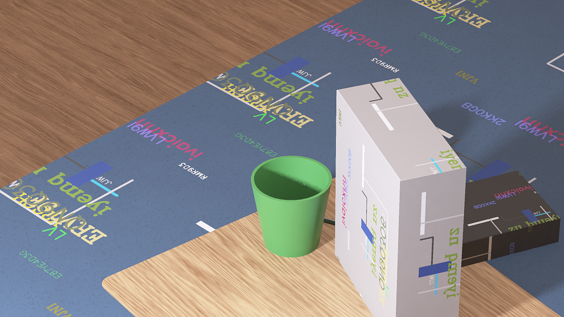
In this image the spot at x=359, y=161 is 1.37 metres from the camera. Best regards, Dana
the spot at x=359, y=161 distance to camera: 1.37 metres
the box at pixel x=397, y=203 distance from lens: 1.31 metres
